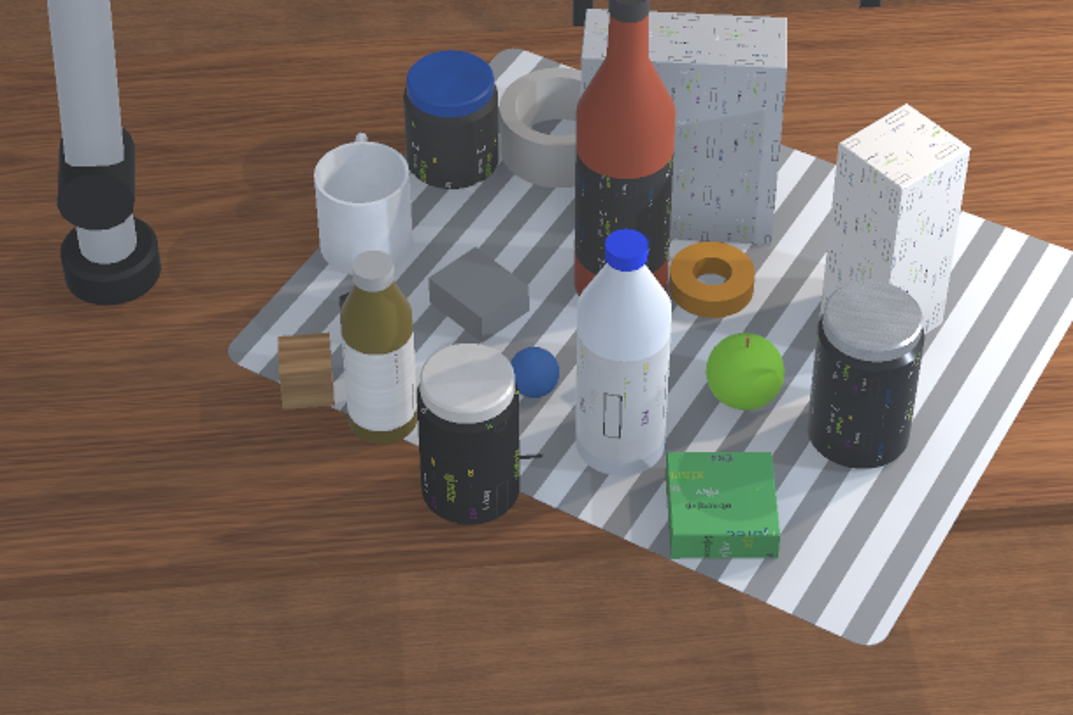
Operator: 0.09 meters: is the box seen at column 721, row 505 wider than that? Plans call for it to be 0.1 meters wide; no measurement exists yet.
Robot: no
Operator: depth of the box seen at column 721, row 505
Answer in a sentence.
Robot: The camera depth at the box seen at column 721, row 505 is 1.77 meters.
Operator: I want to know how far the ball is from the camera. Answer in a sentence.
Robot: The range from the camera to the ball is 1.86 meters.
